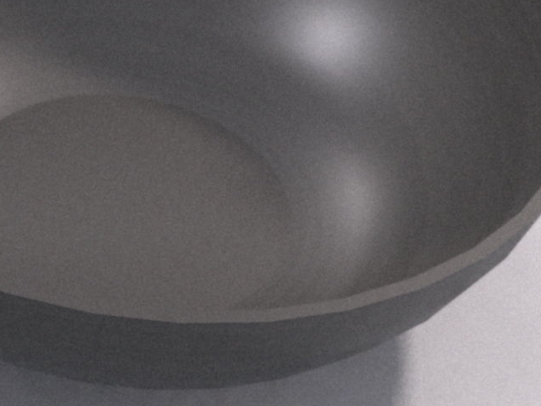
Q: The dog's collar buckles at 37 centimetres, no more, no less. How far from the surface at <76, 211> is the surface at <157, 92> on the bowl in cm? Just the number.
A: 4.5
